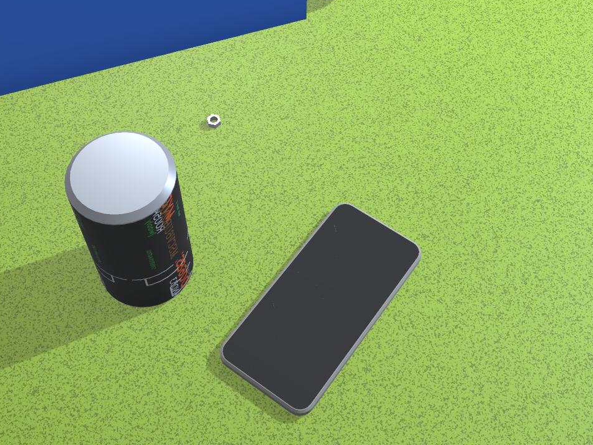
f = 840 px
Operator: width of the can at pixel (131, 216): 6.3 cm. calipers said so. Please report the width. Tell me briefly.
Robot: Measured across, the can at pixel (131, 216) comes to 6.3 cm.
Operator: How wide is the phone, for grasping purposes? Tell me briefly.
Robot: The width of the phone is 7.3 cm.
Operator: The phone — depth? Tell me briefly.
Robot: The distance from the camera to the phone is 57 cm.
